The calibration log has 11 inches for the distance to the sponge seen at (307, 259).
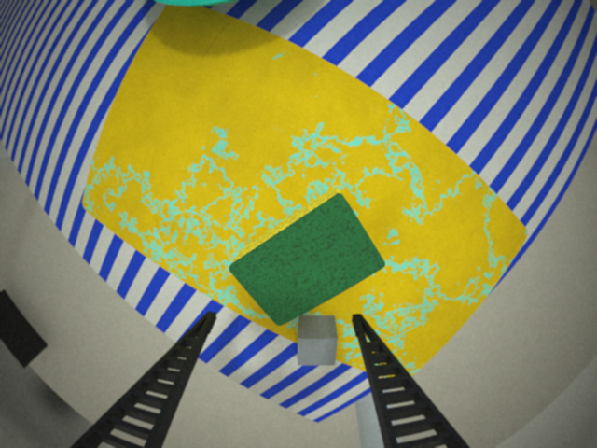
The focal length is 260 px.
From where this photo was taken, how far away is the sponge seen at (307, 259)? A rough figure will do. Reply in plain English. The camera is 11 inches from the sponge seen at (307, 259).
